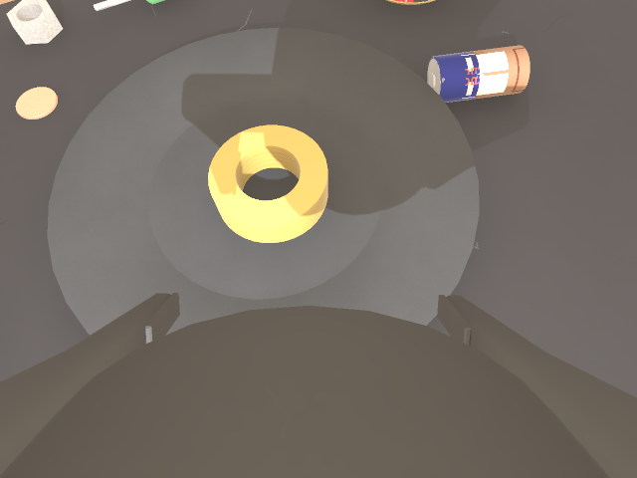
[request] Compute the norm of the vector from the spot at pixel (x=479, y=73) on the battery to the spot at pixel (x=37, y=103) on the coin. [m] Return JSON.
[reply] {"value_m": 0.259}
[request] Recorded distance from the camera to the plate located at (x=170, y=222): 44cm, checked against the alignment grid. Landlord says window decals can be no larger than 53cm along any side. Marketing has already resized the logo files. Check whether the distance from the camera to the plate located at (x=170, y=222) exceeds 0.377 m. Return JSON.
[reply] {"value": true}
